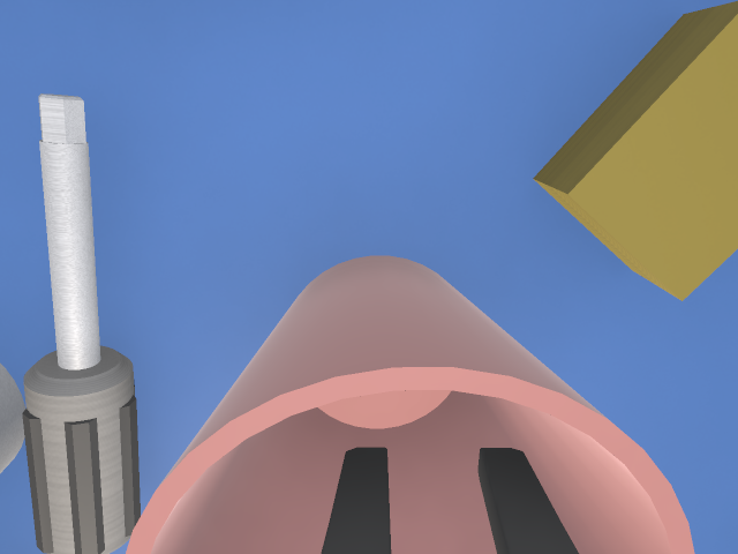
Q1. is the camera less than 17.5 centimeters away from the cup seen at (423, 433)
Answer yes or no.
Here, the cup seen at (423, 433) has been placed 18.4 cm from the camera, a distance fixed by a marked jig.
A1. no

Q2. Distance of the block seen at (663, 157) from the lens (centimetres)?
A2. 14.2

